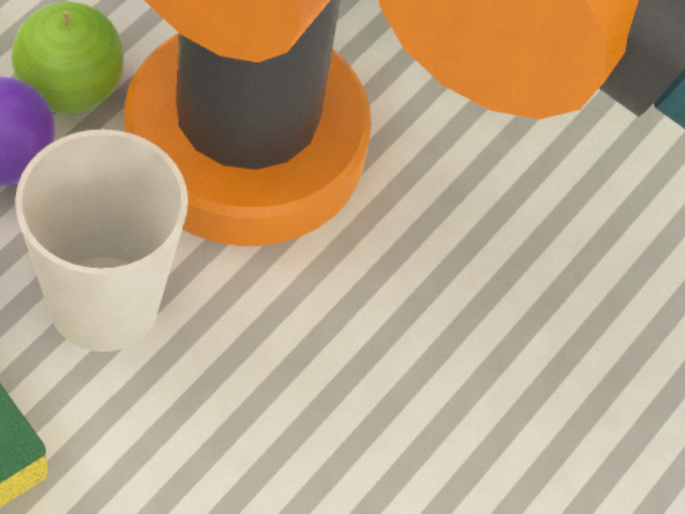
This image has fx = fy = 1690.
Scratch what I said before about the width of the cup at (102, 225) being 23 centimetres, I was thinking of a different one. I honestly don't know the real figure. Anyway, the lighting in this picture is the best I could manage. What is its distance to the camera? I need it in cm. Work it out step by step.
Physical span ≈ 7.5 cm
Edges: (16, 214), (172, 260)
Span in the image = √((172 − 16)² + (260 − 214)²) = 163 px
Depth = focal length × physical span ÷ span in the image = 1690 × 7.5 ÷ 163 = 77.8 cm
